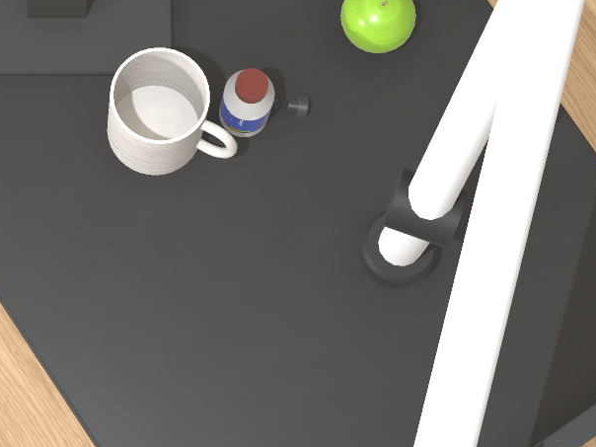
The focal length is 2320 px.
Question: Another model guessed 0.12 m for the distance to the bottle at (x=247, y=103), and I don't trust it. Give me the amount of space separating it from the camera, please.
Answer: 2.11 m.

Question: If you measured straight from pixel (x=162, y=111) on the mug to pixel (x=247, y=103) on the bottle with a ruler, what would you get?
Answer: 0.11 m.

